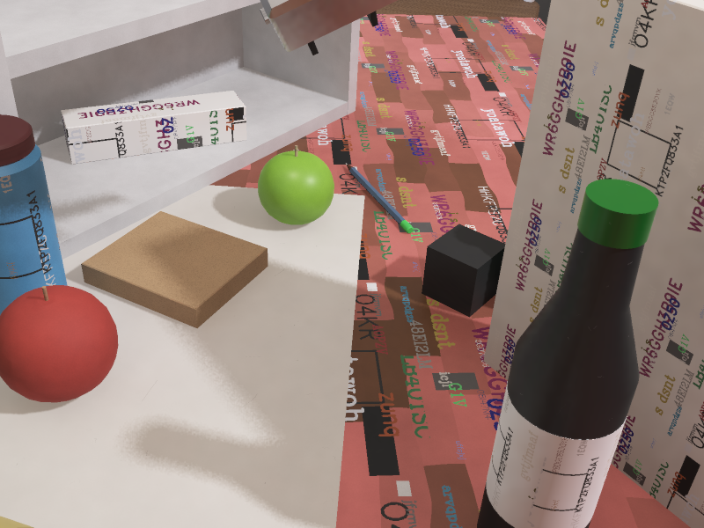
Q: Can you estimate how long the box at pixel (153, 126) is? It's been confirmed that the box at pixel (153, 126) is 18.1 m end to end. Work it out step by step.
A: 18.1 m can't be right, so I'll go by the picture.
Distance from the camera ≈ 79.2 cm
Endpoints: (65, 137), (245, 112)
Span in pixels = √((245 - 65)² + (137 - 112)²) = 182 px
Focal length ≈ 780 px
Real span = distance from the camera · span in pixels / focal length = 79.2 · 182 / 780 = 18.5 cm
